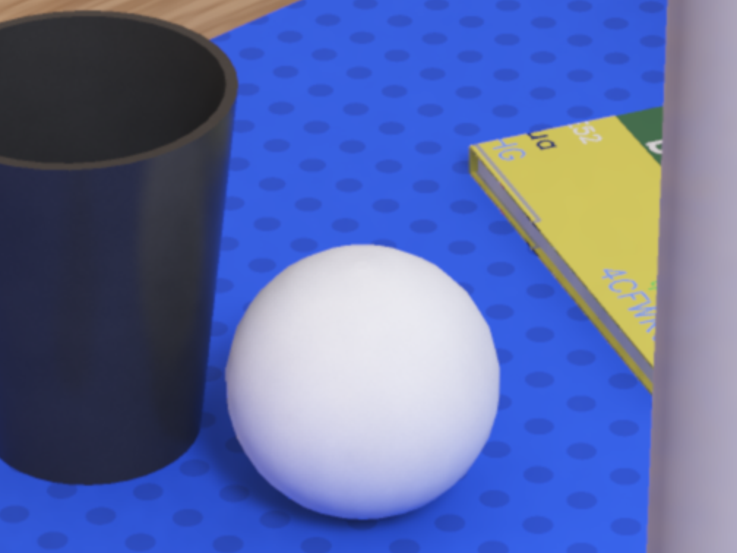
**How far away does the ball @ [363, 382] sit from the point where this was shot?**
I'd estimate 94.4 centimetres.

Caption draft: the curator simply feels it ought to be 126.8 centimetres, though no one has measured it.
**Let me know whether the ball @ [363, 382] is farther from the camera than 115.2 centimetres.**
No.

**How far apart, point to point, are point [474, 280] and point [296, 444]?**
The distance is about 14.2 centimetres.

